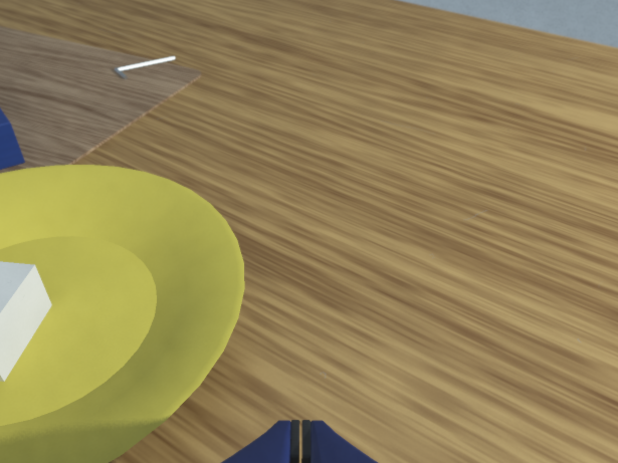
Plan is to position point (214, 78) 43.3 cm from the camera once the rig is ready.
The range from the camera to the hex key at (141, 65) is 41 cm.
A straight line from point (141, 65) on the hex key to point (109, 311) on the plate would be 27.1 cm long.
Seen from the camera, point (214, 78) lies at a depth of 40.6 cm.
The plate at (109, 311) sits 20.7 cm from the camera.
